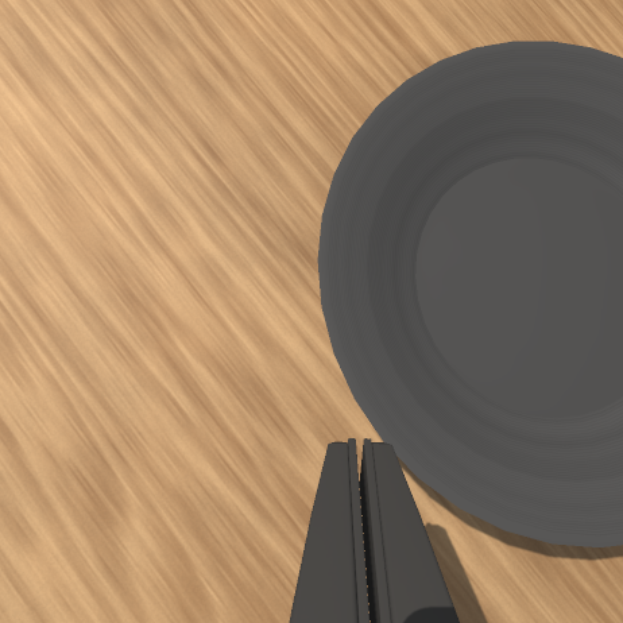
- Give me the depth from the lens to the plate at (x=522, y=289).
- Around 19.4 centimetres.
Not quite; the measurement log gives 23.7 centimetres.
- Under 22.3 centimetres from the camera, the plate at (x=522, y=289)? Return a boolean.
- False
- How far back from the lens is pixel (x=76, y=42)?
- Around 23.8 centimetres.
